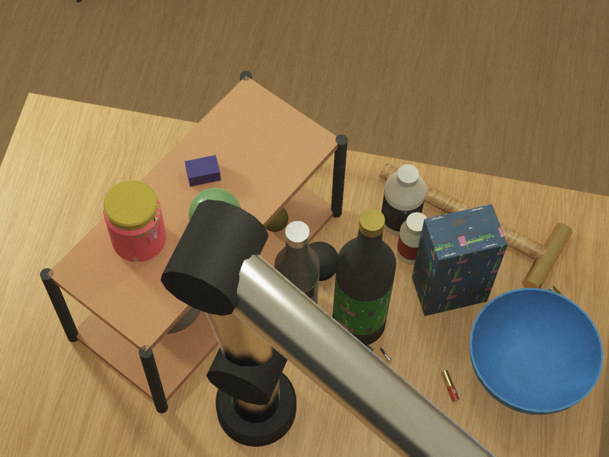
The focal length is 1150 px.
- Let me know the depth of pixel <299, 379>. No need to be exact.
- I'd say 159 cm.
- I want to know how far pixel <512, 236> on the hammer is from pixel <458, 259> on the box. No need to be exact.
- Somewhere around 21 cm.
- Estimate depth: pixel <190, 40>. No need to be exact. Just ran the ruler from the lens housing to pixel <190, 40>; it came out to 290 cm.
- The depth is 290 cm.
